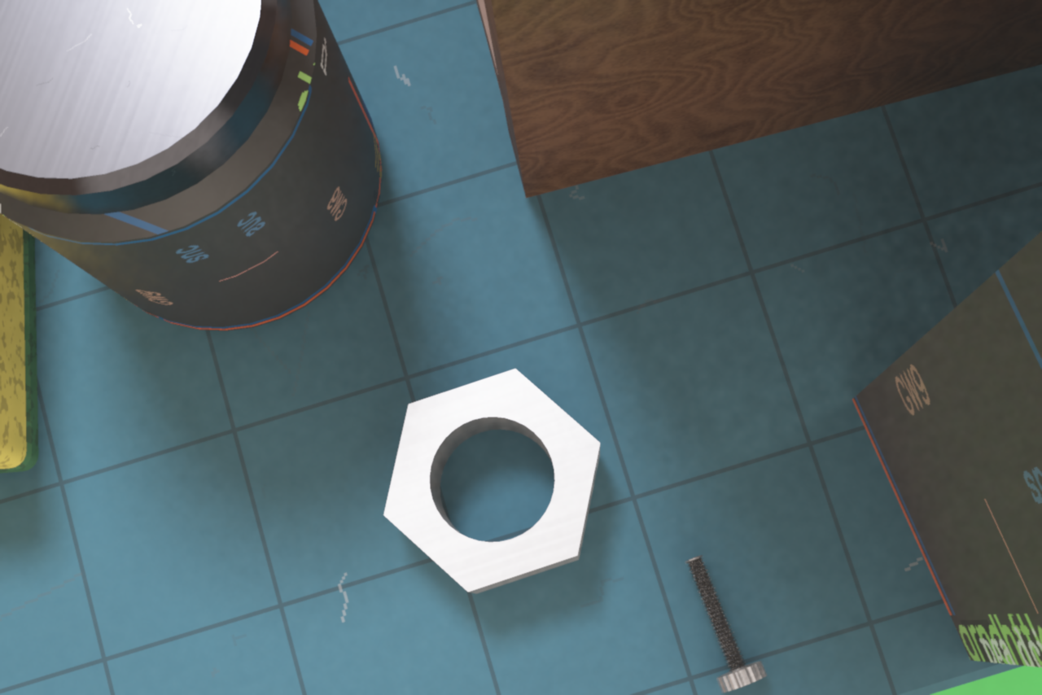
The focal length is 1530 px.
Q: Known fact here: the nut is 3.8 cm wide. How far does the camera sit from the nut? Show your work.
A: Actual span = 3.8 cm (your figure)
Edge pixels: (395, 461), (590, 500)
Span in the image = √((590 − 395)² + (500 − 461)²) = 199 px
Depth = focal length × actual span / span in the image = 1530 × 3.8 / 199 = 29.2 cm
